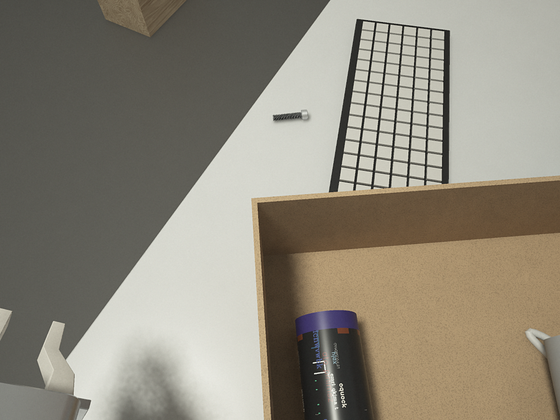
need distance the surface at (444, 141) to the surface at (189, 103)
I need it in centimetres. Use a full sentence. The Euclidean distance from the surface at (444, 141) to the surface at (189, 103) measures 125 cm.
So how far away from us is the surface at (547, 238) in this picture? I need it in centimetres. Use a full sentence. The camera is separated from the surface at (547, 238) by 44 cm.
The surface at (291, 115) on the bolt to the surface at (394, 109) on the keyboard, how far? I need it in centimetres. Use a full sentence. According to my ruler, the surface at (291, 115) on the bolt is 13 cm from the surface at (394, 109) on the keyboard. Measured point to point, the surface at (291, 115) on the bolt and the surface at (394, 109) on the keyboard are 13 cm apart.
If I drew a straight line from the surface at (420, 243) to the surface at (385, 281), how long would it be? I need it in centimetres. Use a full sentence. In the real scene, the surface at (420, 243) and the surface at (385, 281) are separated by 6 cm, point to point.
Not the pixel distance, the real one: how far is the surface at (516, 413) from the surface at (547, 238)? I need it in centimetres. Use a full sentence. The segment joining the surface at (516, 413) and the surface at (547, 238) has a length of 19 cm.
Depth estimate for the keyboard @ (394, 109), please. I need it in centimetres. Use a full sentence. The scene depth at the keyboard @ (394, 109) is 53 cm.
